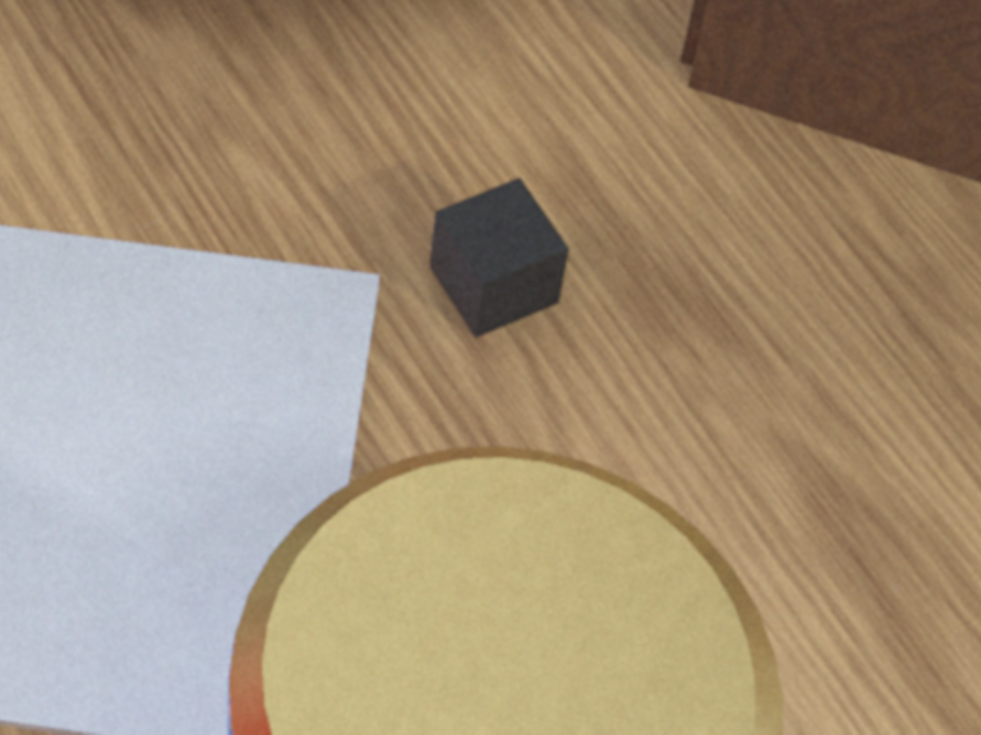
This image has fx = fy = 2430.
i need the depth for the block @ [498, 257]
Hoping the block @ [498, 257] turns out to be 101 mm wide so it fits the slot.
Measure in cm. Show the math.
True size ≈ 2.5 cm
Opposite edges: (440, 281), (557, 231)
Size in pixels = √((557 − 440)² + (281 − 231)²) = 127 px
Depth = focal length × true size ÷ size in pixels = 2430 × 2.5 ÷ 127 = 47.8 cm
